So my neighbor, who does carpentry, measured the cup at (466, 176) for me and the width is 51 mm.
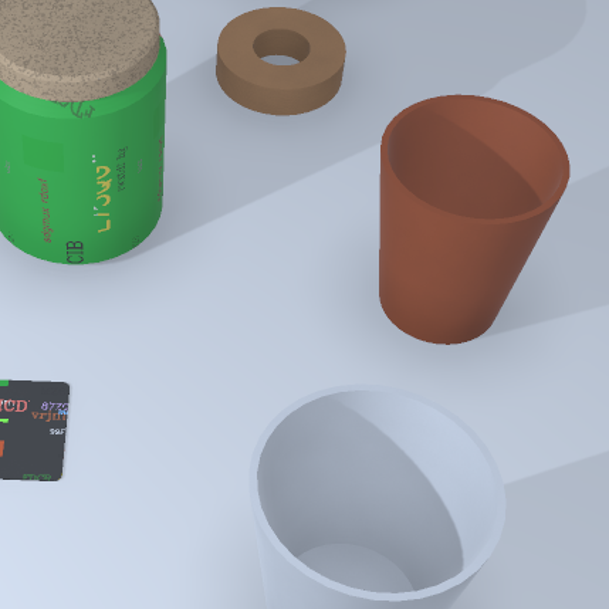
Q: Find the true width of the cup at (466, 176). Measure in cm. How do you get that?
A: Actual size = 5.1 cm (as stated)
No estimate is needed, so the answer is 5.1 cm.
